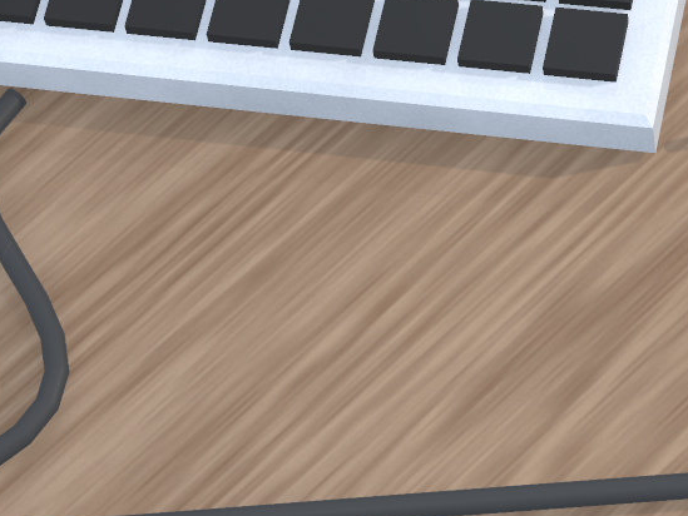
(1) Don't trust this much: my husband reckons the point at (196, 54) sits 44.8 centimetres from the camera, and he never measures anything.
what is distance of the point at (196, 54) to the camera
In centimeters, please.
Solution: 82.1
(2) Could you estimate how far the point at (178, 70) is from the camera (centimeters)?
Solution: 82
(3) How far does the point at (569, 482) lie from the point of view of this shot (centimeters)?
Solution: 76.4
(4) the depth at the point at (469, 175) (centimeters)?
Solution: 81.1
